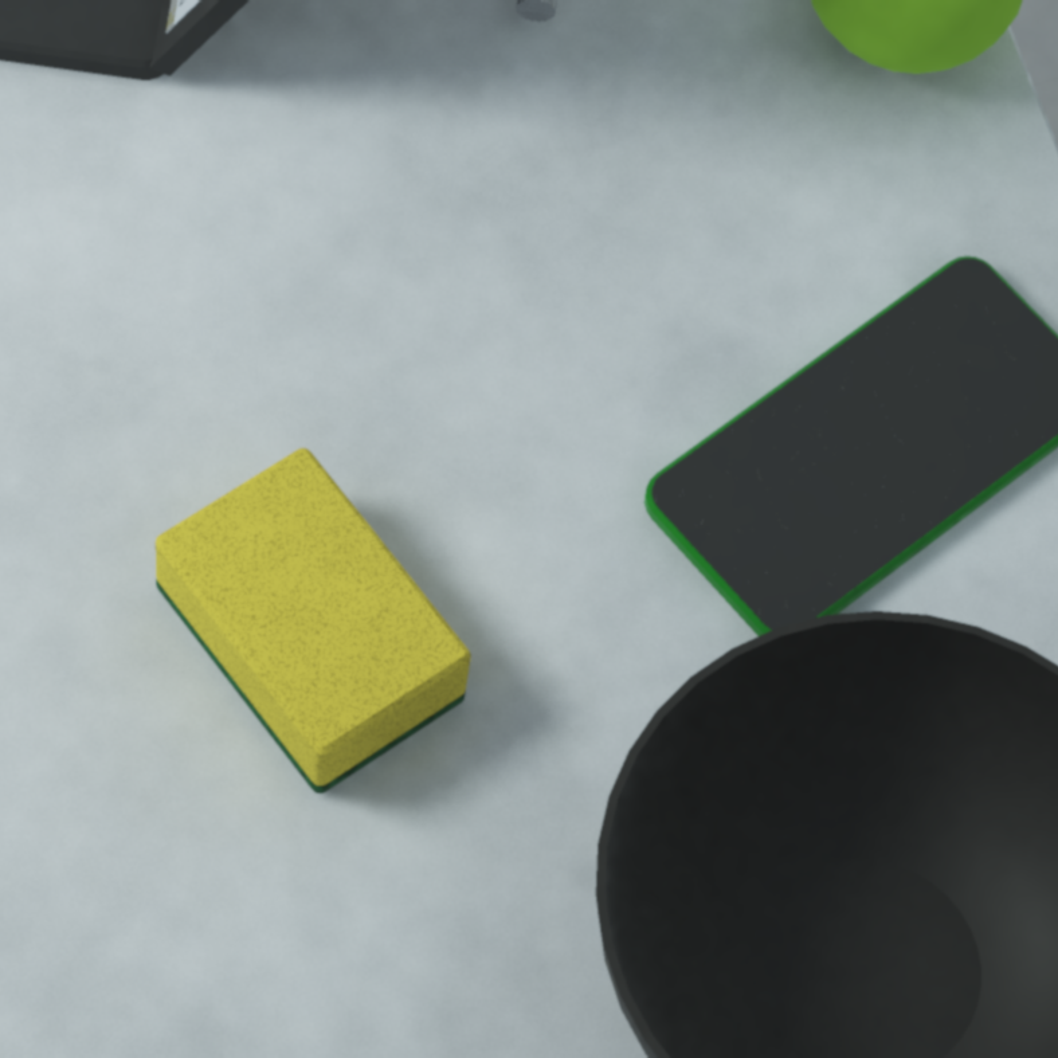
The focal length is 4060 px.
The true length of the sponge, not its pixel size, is 0.3 feet.
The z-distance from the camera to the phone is 4.6 feet.
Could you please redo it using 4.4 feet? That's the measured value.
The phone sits 4.4 feet from the camera.
